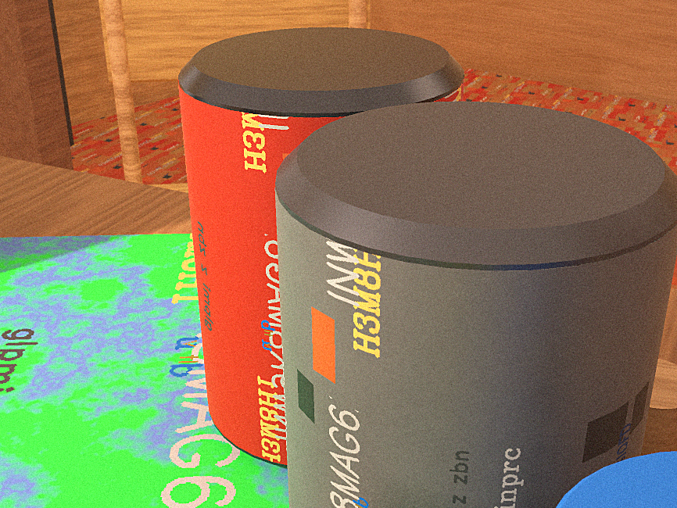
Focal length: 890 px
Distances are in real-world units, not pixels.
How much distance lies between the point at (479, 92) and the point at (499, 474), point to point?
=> 141 in
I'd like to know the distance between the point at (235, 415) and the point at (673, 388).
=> 4.7 in
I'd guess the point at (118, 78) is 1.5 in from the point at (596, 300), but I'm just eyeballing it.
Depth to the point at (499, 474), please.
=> 5.9 in
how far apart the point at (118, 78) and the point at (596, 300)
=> 53.7 in
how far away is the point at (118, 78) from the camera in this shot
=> 55.6 in
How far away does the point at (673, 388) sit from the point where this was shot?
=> 9.3 in
